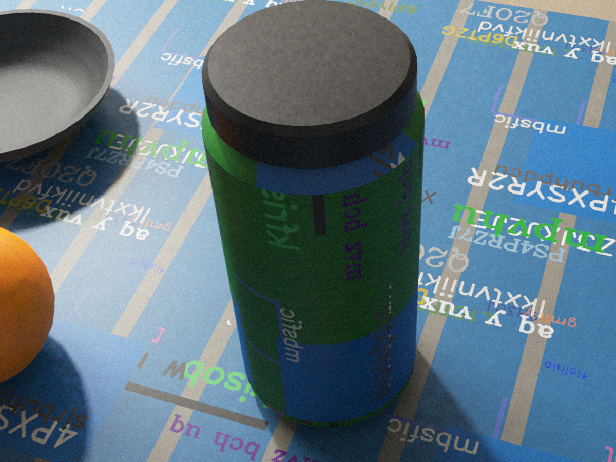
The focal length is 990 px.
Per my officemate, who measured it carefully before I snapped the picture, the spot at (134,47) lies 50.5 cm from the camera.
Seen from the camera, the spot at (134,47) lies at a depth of 50.5 cm.
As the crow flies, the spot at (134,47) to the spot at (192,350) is 19.6 cm.
